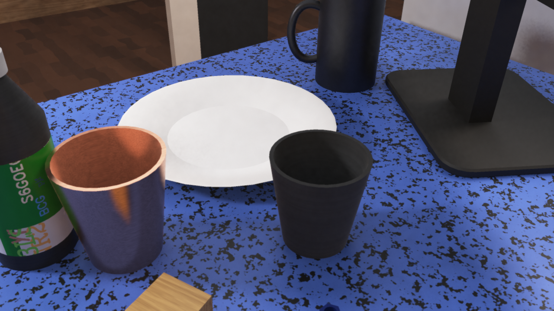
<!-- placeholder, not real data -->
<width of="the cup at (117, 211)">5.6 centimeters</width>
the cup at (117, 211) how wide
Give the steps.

Distance from the camera: about 33.3 cm
Opposite edges: (70, 221), (165, 173)
Size in the image = sqrt((165 - 70)^2 + (221 - 173)^2) = 106 px
Focal length: about 500 px
Real size = distance from the camera * size in the image / focal length = 33.3 * 106 / 500 = 7.1 cm
